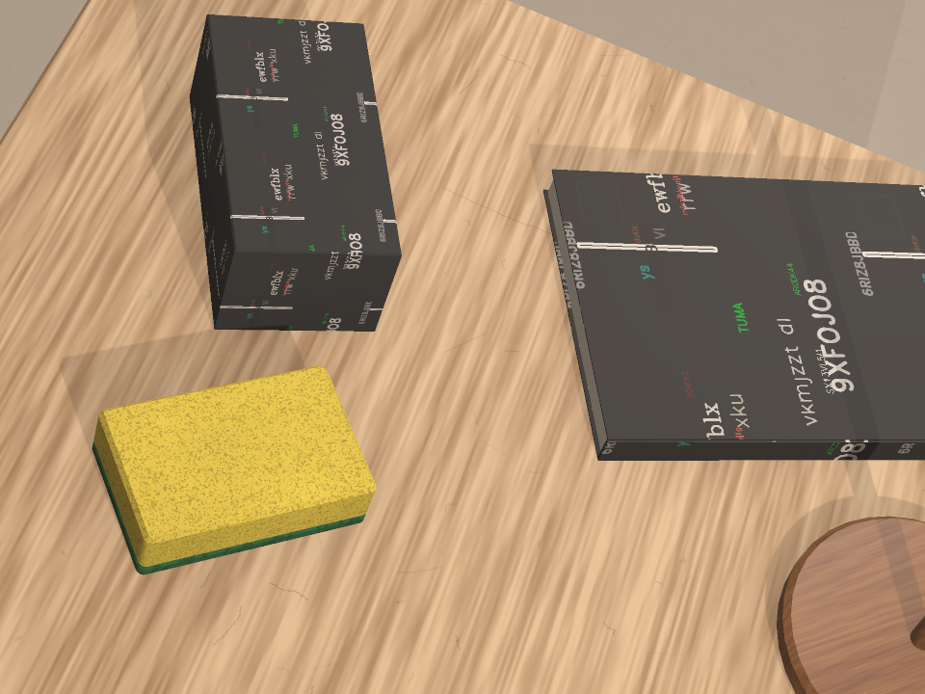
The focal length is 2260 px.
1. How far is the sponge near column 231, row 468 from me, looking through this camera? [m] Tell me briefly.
The distance between the lens and the sponge near column 231, row 468 is 0.958 m.
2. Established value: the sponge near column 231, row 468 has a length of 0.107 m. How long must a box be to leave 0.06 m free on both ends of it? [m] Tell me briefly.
It works out to 0.227 m.
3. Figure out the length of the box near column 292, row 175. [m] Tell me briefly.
The overall length of the box near column 292, row 175 works out to 0.15 m.
